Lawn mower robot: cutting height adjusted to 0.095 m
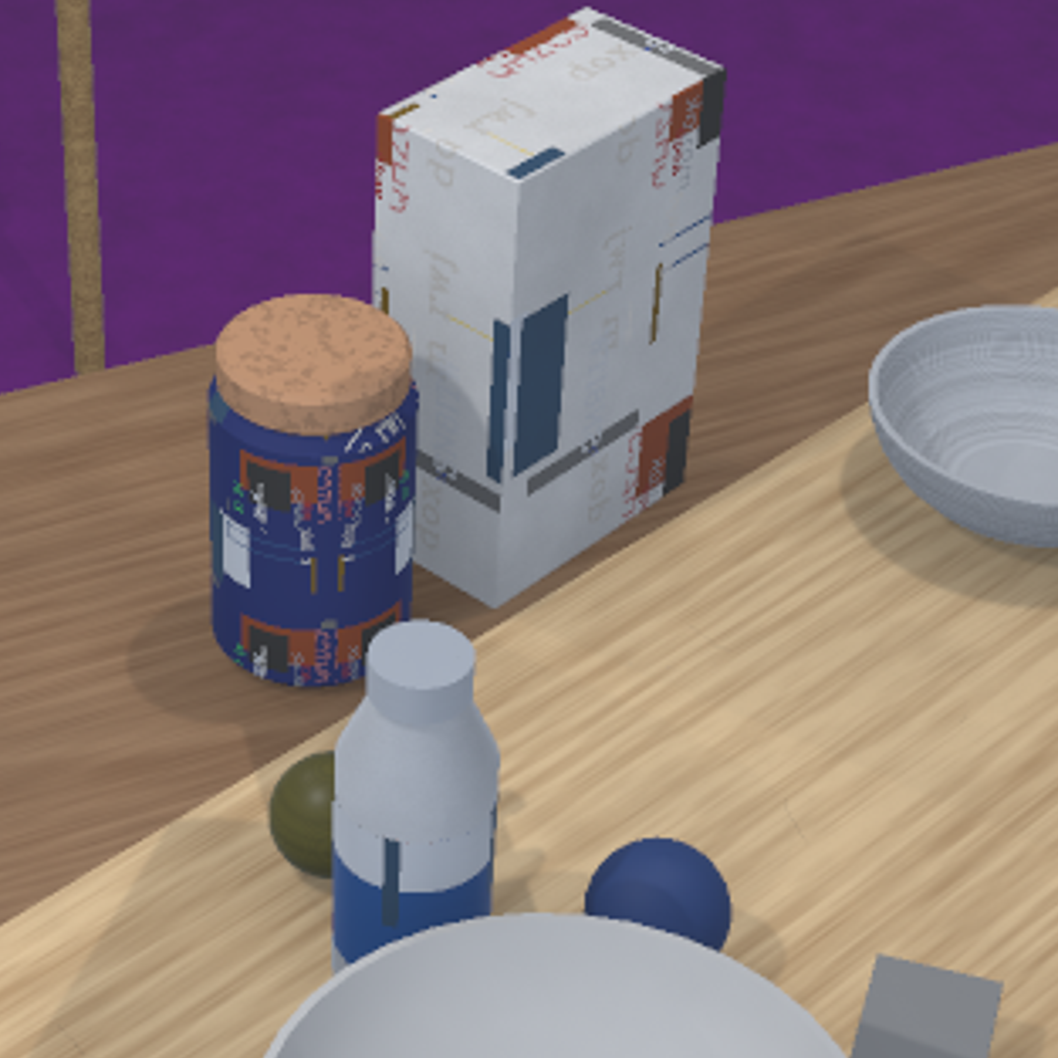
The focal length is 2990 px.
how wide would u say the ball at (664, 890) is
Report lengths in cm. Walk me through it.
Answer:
Depth ≈ 88.5 cm
Edges: (600, 868), (727, 904)
Span in the image = √((727 − 600)² + (904 − 868)²) = 132 px
True span = depth × span in the image ÷ focal length = 88.5 × 132 ÷ 2990 = 3.9 cm
